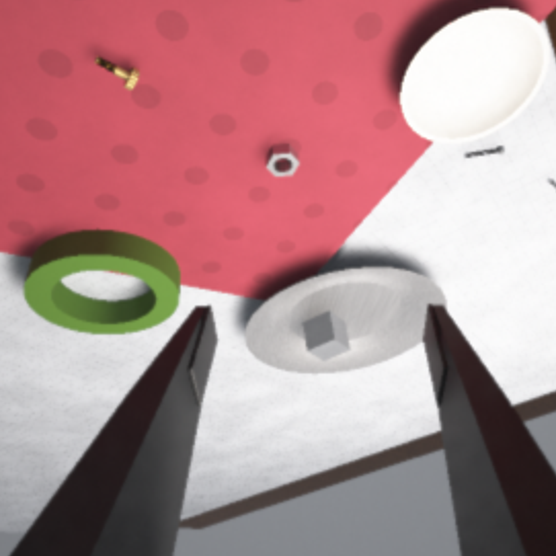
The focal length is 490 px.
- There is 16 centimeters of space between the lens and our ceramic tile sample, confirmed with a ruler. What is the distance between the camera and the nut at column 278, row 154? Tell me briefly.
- That's 31.7 centimeters.
